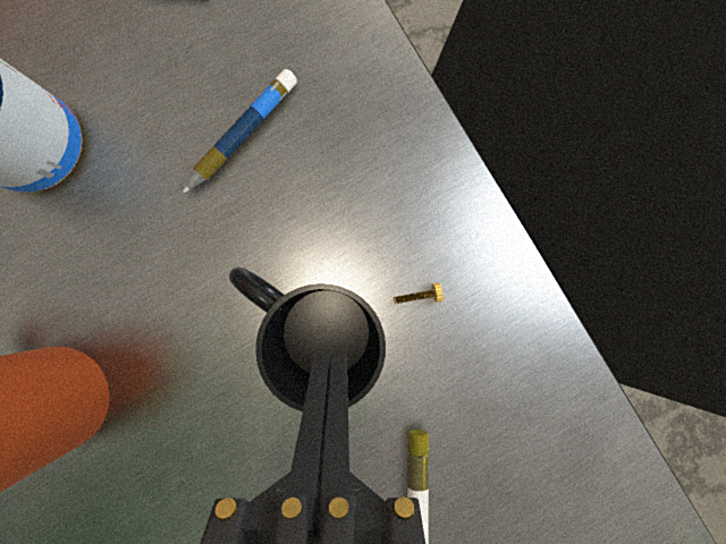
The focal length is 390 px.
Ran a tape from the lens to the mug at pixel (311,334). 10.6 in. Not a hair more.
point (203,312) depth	10.6 in.
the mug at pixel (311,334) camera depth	10.6 in.
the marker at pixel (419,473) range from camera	10.2 in.
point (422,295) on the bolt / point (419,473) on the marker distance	4.6 in.
